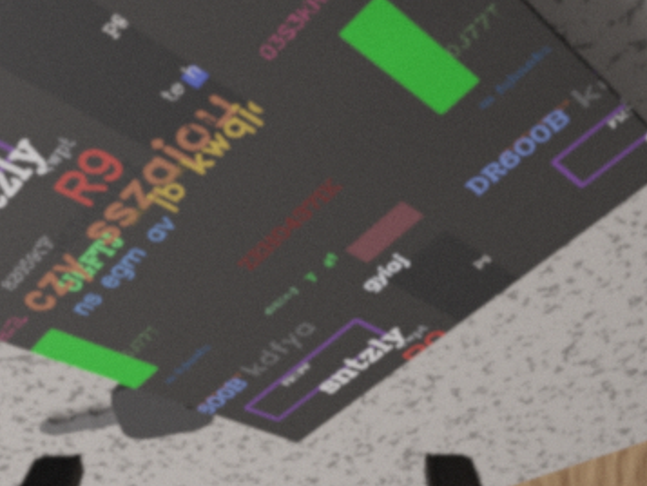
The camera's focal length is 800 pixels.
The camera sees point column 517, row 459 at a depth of 29.2 cm.
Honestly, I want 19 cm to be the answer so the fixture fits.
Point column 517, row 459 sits 29.2 cm from the camera.
